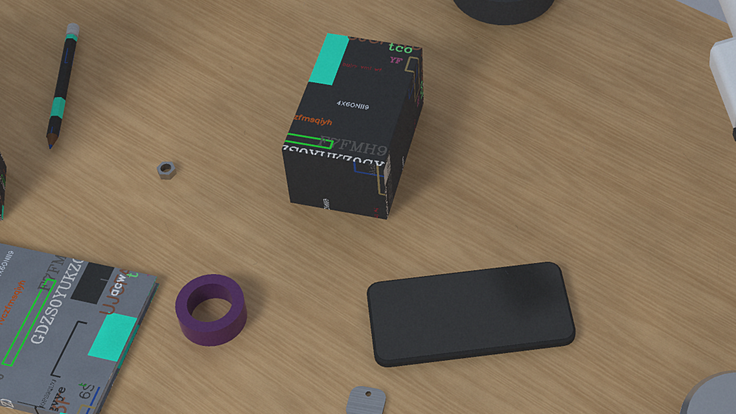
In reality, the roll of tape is 2 in wide.
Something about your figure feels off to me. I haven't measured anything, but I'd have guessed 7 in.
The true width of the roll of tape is 2 in.
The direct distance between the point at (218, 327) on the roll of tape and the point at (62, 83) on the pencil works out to 11 in.
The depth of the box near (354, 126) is 37 in.
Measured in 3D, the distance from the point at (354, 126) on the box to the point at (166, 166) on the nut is 6 in.
